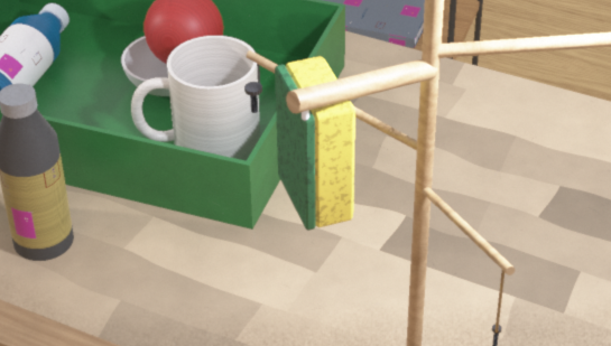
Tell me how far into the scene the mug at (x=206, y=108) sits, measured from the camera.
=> 1.215 metres
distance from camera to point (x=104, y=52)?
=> 1.425 metres
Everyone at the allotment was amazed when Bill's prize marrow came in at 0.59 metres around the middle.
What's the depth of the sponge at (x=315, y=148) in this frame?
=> 0.789 metres
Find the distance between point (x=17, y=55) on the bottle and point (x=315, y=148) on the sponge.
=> 0.624 metres
